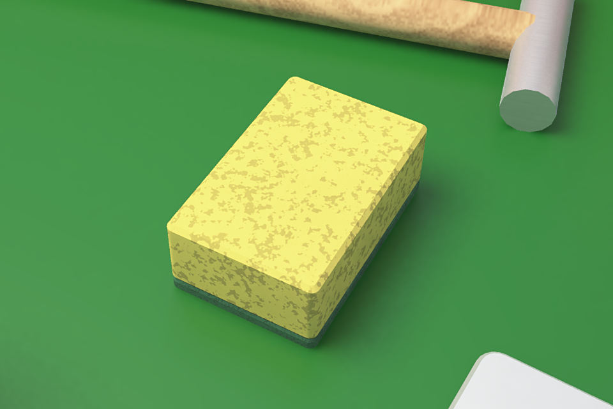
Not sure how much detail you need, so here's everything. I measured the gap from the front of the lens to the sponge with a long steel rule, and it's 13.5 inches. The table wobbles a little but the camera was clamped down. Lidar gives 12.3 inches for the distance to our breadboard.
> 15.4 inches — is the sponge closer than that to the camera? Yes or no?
yes
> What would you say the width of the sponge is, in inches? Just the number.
2.4
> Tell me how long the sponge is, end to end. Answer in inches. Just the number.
3.5
